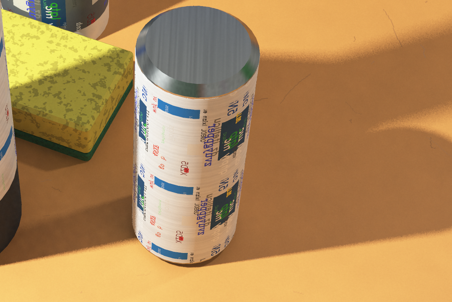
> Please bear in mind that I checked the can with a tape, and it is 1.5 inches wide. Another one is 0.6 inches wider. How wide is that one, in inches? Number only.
2.1
